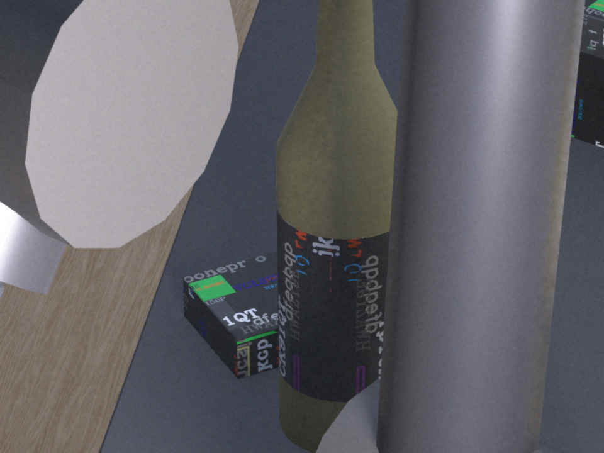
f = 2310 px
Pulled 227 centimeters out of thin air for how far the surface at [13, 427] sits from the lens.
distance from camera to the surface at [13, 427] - 273 centimeters
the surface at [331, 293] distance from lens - 128 centimeters
